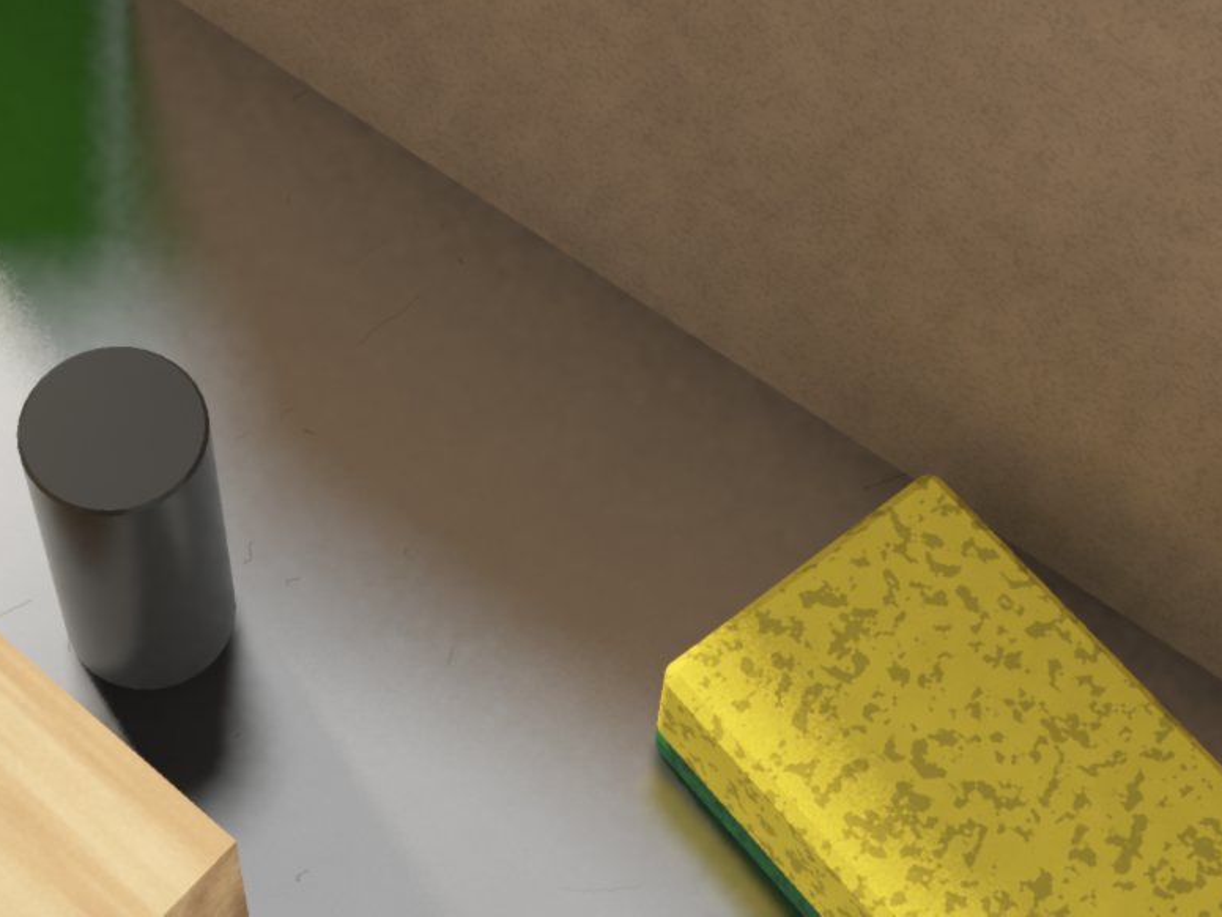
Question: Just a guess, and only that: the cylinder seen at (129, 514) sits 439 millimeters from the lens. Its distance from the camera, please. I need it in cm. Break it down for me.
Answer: Actual size ≈ 2.8 cm
Edge pixels: (43, 541), (218, 494)
Size in the image = √((218 − 43)² + (541 − 494)²) = 181 px
Focal length ≈ 3010 px
Distance = focal length × actual size ÷ size in the image = 3010 × 2.8 ÷ 181 = 46.6 cm
